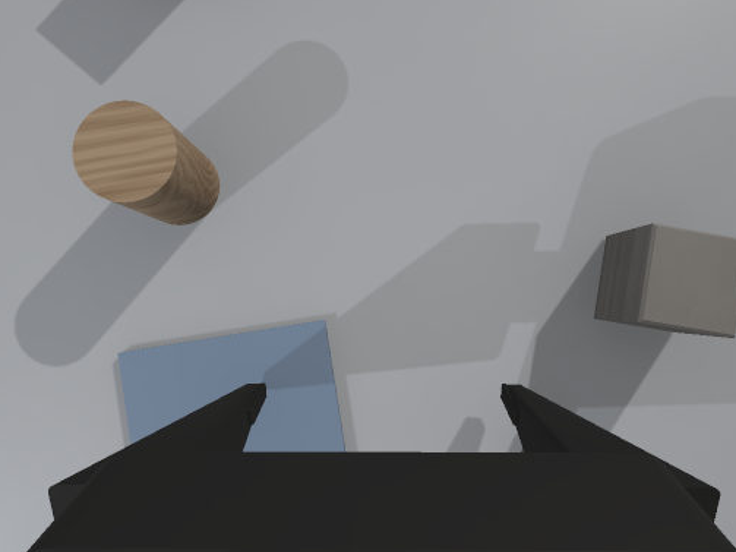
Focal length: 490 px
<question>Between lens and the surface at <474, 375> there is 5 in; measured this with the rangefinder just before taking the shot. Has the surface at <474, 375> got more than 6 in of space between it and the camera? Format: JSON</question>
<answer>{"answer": false}</answer>
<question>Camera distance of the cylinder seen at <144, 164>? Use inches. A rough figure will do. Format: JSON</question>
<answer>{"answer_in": 4}</answer>
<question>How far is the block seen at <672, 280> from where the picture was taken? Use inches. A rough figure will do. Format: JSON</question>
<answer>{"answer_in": 4}</answer>
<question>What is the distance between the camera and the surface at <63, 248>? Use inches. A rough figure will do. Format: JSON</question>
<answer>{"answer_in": 5}</answer>
